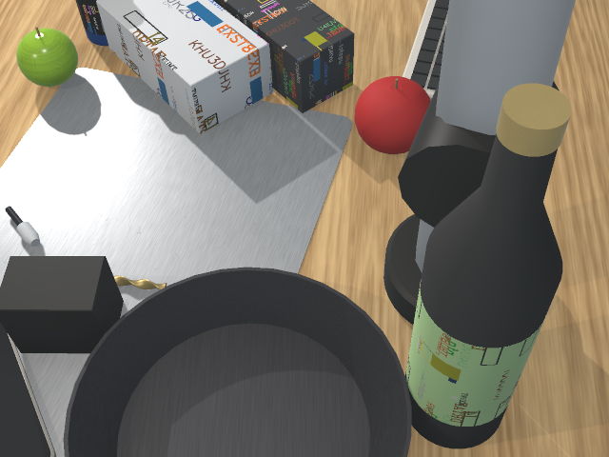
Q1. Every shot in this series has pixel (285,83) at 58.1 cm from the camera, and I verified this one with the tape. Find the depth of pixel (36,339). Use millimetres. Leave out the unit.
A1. 449

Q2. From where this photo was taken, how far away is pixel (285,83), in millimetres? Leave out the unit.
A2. 581

